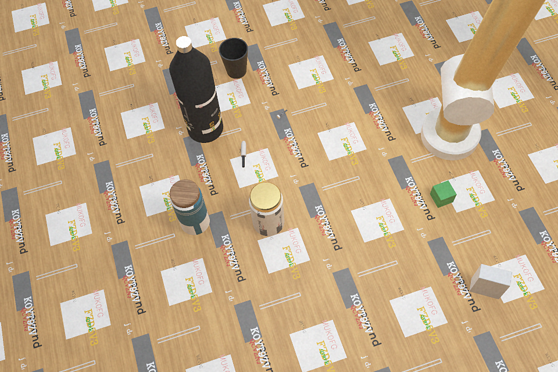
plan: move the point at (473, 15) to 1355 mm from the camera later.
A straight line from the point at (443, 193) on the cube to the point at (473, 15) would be 572 mm long.
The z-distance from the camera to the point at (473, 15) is 1667 mm.
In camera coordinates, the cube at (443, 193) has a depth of 1379 mm.
